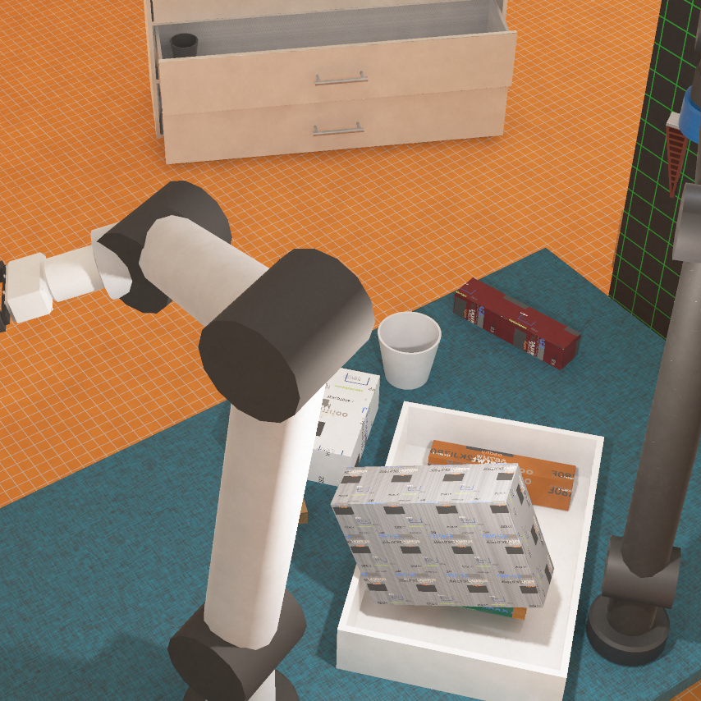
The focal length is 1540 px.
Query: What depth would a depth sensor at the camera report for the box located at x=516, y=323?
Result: Approximately 2.18 meters.
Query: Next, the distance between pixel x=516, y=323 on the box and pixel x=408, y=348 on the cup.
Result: Approximately 0.16 meters.
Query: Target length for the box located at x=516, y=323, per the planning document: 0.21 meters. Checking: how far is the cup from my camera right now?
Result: Approximately 2.18 meters.
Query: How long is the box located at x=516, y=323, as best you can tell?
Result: Approximately 0.19 meters.
